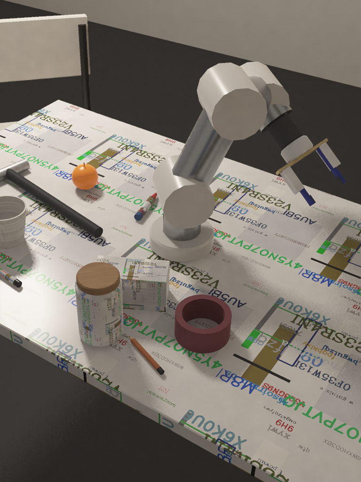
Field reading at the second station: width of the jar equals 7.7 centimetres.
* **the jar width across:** 7.7 centimetres
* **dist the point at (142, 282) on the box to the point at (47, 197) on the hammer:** 40.5 centimetres
